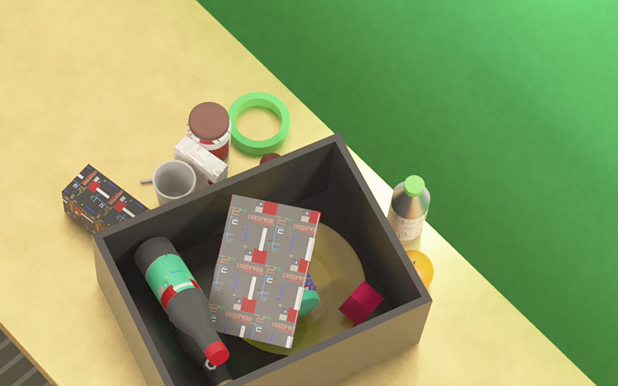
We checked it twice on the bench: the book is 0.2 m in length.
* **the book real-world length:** 0.2 m
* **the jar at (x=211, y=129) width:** 0.07 m
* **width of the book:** 0.14 m
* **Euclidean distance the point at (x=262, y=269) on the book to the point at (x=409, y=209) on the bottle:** 0.26 m
